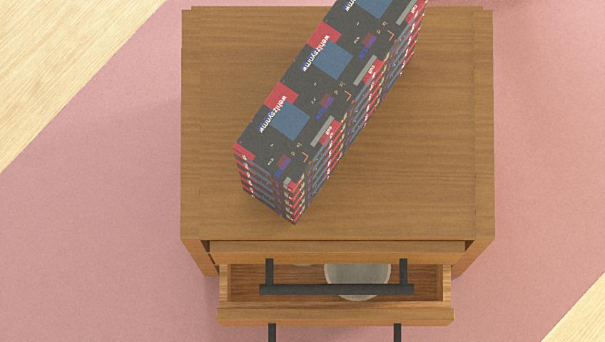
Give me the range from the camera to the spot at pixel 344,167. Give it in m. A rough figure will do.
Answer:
2 m
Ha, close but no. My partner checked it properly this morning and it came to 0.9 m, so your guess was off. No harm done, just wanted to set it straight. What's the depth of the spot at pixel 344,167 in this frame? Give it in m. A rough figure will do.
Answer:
0.9 m
